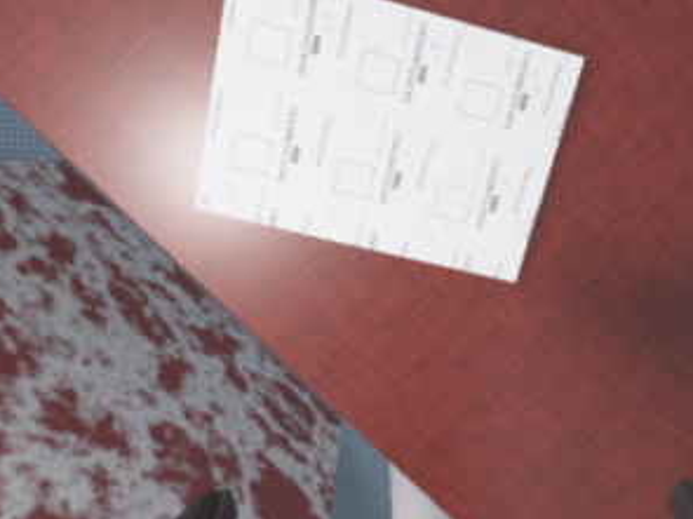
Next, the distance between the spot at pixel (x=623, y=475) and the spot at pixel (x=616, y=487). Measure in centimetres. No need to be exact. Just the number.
1

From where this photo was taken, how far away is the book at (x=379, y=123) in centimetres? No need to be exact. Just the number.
32

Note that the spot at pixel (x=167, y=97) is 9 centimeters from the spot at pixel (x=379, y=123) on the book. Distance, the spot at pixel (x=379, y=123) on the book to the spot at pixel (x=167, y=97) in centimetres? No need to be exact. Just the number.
9

